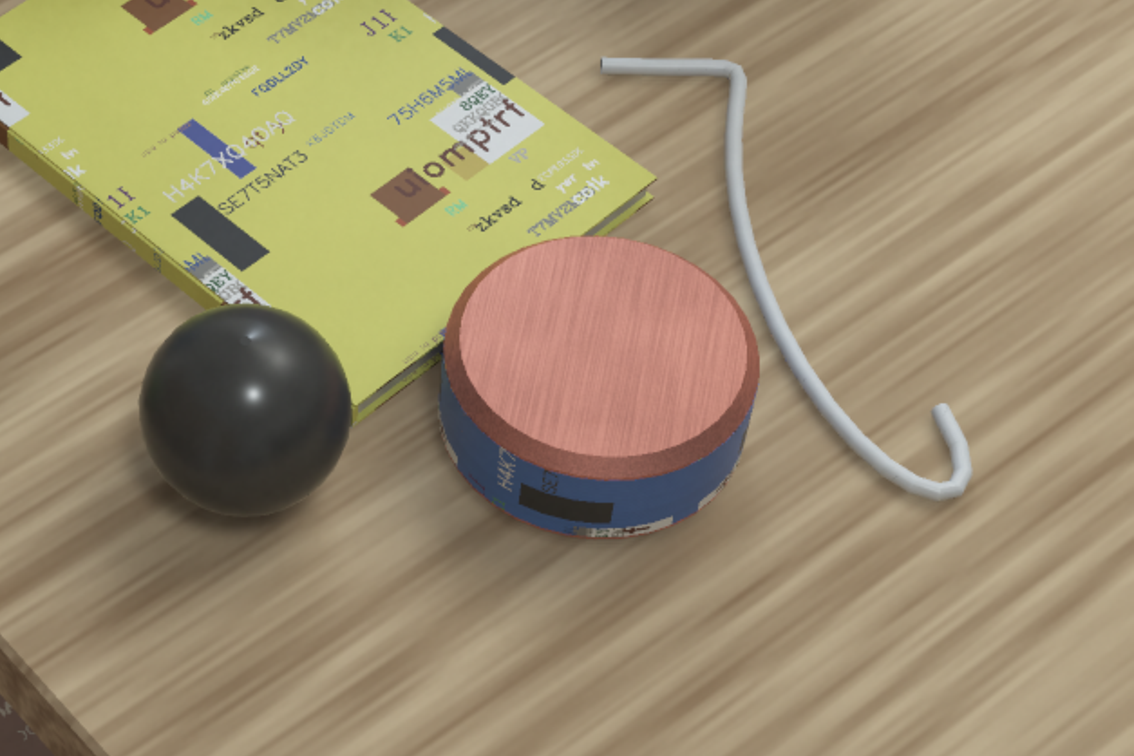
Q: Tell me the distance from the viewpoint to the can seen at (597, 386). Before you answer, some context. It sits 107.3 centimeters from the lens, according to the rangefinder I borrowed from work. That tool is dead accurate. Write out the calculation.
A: Depth ≈ 107.3 cm (from the question)
There's nothing to calculate: the depth is 107.3 cm.
